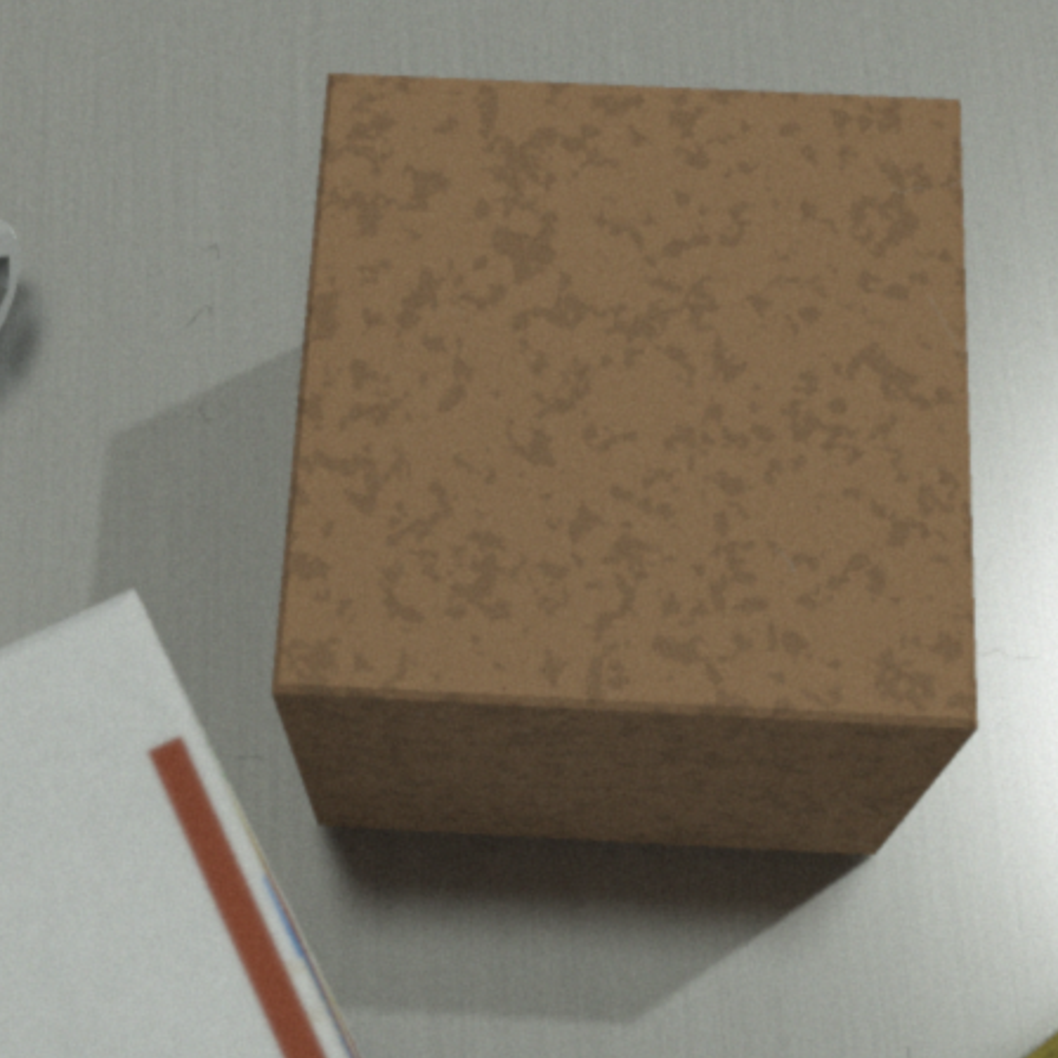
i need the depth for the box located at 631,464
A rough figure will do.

22 centimeters

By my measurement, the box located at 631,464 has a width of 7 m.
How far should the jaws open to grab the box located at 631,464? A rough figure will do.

I think there's been a mix-up: it looks like 7 centimeters, not 7 m.

